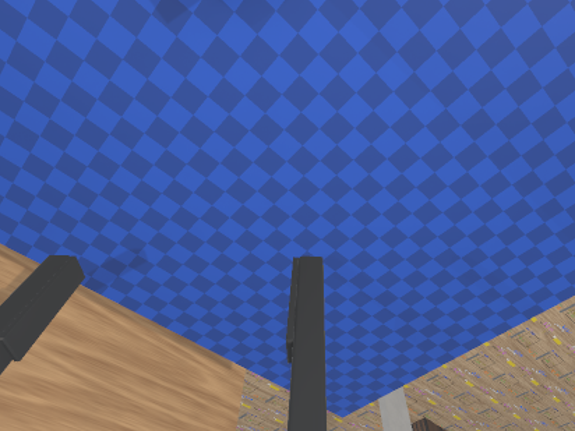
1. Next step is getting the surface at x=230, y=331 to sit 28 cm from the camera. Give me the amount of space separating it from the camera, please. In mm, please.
321 mm
